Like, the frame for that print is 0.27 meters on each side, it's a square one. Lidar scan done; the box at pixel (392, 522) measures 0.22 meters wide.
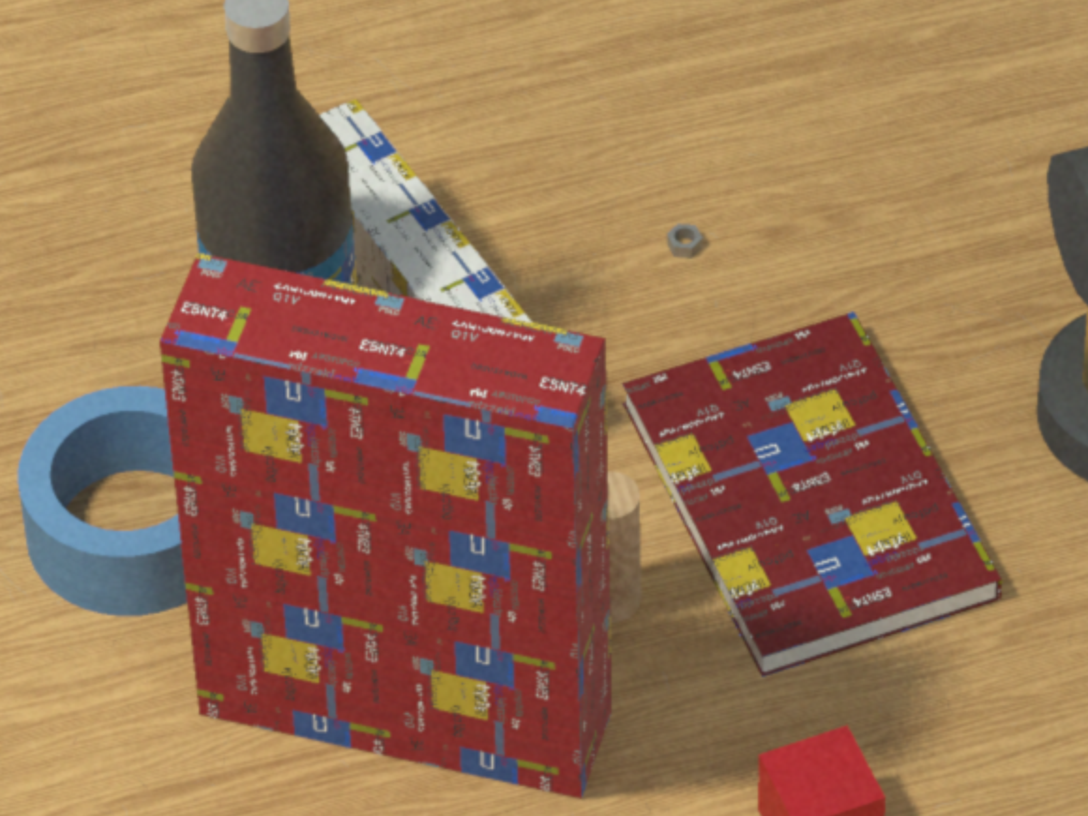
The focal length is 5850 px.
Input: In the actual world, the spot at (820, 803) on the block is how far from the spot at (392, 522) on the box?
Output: Straight line: 0.27 meters.
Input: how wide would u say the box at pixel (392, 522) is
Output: 0.22 meters wide.
